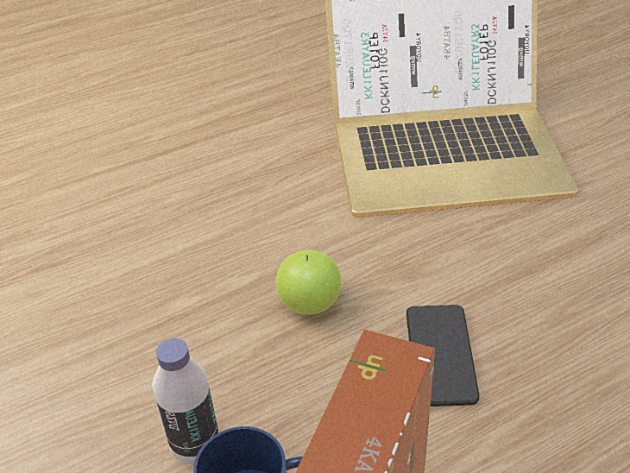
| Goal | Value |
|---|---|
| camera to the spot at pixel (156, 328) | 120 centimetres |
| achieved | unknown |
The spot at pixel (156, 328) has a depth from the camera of 101.9 centimetres.
